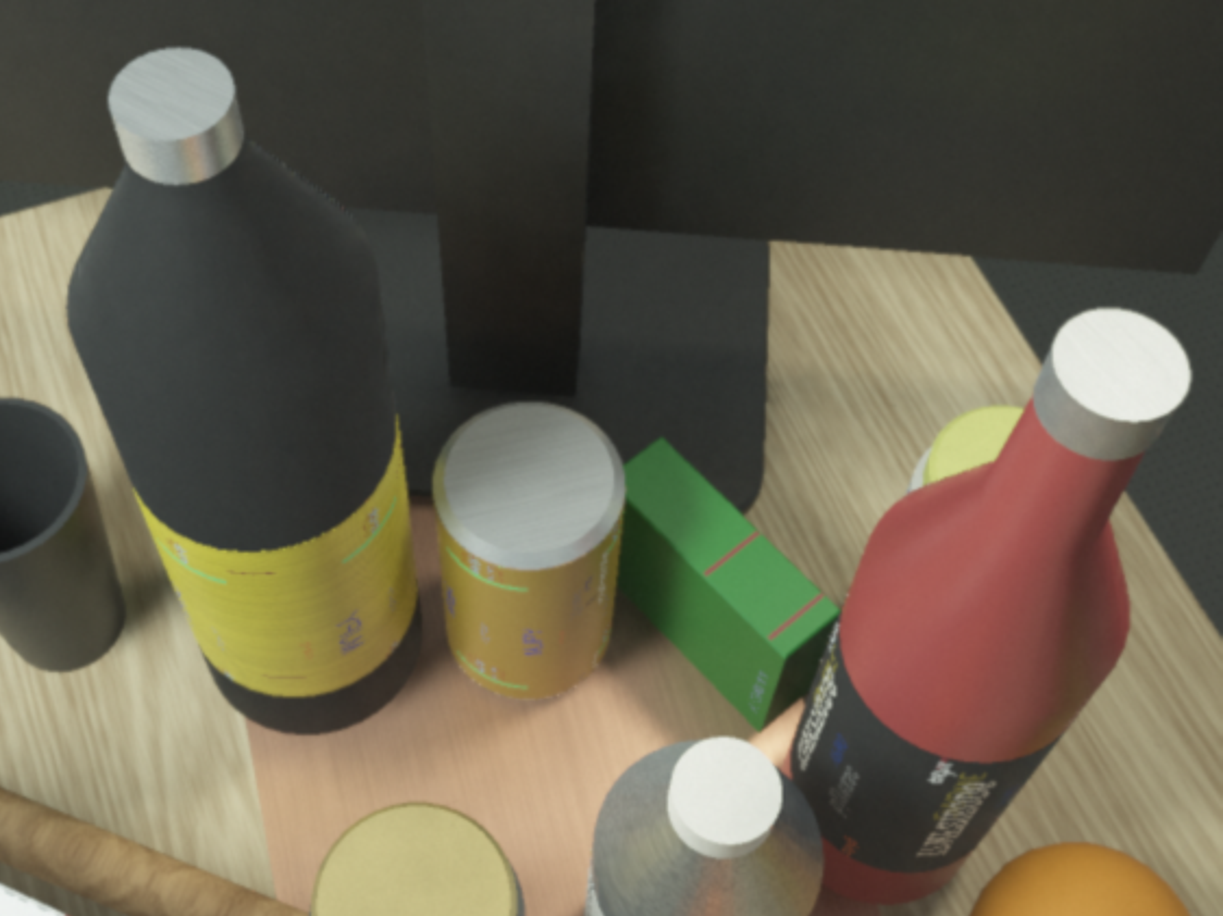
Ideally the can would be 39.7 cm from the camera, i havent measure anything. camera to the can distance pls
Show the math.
True size ≈ 6.1 cm
Edge pixels: (440, 551), (616, 551)
Size in the image = 616 − 440 = 176 px
Focal length ≈ 1640 px
Depth = focal length × true size ÷ size in the image = 1640 × 6.1 ÷ 176 = 56.8 cm
